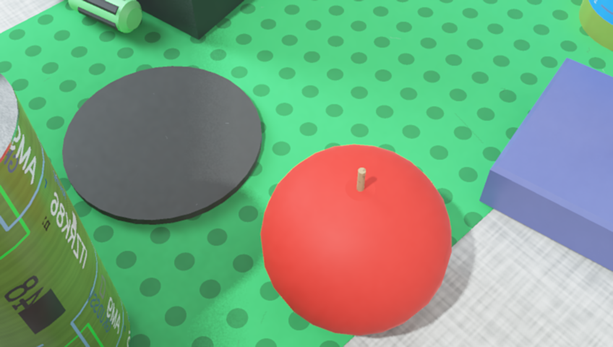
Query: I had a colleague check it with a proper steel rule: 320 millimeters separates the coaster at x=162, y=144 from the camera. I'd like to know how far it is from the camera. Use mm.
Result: 320 millimeters
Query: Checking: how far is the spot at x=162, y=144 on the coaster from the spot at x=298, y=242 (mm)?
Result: 118 millimeters
